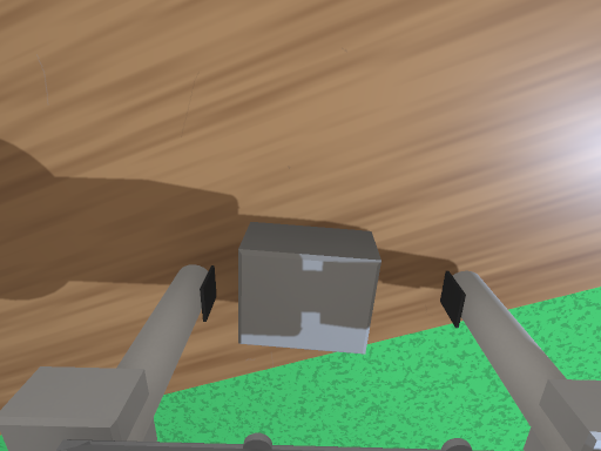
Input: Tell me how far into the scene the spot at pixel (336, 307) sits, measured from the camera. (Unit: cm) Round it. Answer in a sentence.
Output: The distance from the camera to the spot at pixel (336, 307) is 12 centimeters.
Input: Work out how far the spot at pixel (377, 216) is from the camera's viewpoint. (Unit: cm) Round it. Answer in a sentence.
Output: The z-distance from the camera to the spot at pixel (377, 216) is 14 centimeters.
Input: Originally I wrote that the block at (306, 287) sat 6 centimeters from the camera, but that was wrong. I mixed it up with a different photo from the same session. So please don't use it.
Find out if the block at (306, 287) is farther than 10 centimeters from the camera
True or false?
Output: true
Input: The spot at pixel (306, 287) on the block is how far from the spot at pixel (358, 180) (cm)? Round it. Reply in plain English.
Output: Straight-line distance, the spot at pixel (306, 287) on the block to the spot at pixel (358, 180): 4 centimeters.
